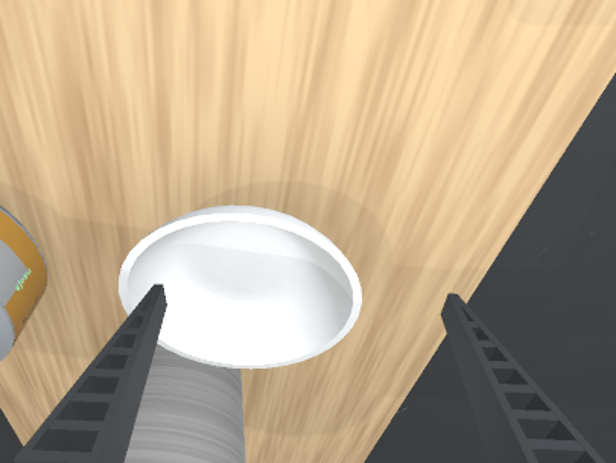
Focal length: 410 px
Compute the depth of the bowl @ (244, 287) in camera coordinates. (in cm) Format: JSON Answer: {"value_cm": 17}
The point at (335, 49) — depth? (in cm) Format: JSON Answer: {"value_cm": 10.9}
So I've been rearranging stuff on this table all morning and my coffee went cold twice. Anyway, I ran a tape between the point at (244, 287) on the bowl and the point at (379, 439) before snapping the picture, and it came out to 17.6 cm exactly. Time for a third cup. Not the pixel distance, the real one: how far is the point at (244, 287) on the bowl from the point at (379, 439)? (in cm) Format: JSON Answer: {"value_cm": 17.6}
